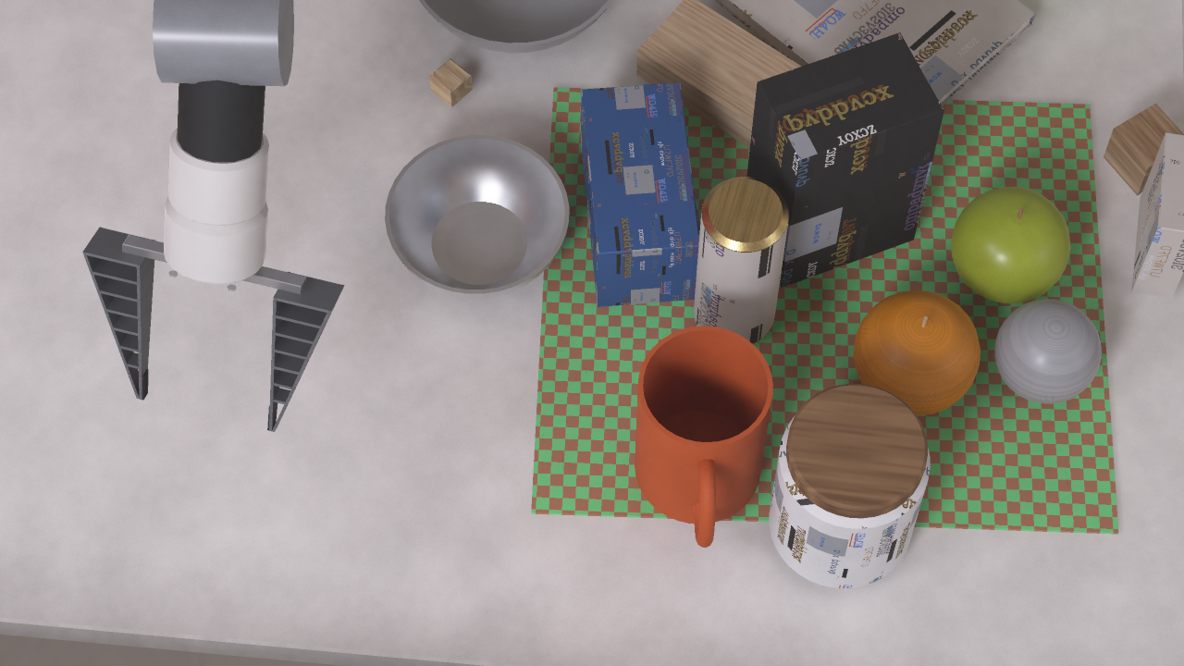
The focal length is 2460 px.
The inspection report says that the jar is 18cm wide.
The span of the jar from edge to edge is 18cm.
